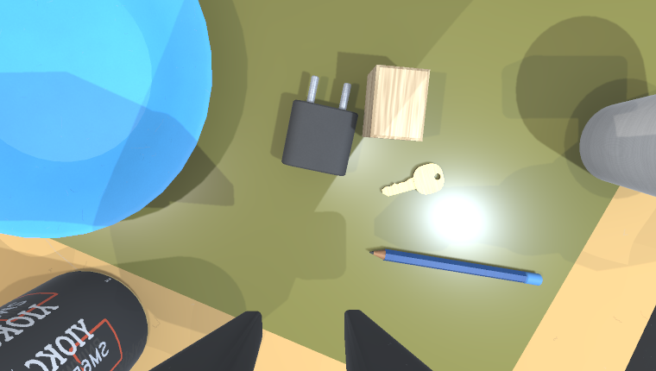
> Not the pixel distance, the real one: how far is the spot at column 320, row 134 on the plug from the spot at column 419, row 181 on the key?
Roughly 7 centimeters in a straight line.
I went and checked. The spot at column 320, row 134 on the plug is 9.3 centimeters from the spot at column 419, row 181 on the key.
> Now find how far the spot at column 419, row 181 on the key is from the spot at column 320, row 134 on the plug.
Using the given value, 9.3 centimeters.
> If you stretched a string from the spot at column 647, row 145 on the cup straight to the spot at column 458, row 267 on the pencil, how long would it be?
I get 15.3 centimeters.
